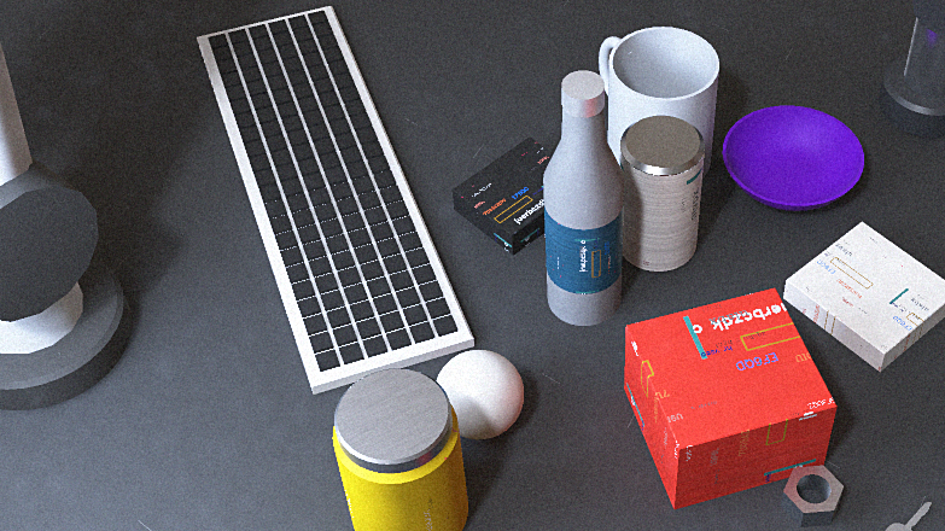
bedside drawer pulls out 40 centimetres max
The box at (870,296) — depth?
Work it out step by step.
Real span ~ 10.7 cm
Edge pixels: (819, 254), (923, 333)
Span in the image = sqrt((923 - 819)**2 + (333 - 254)**2) = 131 px
Focal length ~ 1450 px
Depth = focal length * real span / span in the image = 1450 * 10.7 / 131 = 118.4 cm
